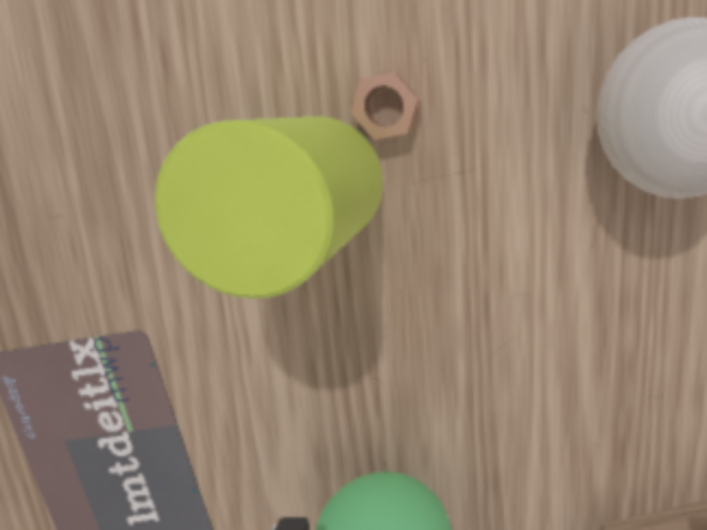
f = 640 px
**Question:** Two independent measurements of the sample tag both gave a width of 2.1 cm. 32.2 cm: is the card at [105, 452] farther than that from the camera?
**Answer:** No.

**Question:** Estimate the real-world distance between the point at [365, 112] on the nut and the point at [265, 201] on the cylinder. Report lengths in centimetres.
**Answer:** 5.9 cm.

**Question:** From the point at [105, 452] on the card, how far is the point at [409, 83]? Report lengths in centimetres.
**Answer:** 15.7 cm.

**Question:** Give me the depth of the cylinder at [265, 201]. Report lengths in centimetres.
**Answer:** 13.3 cm.

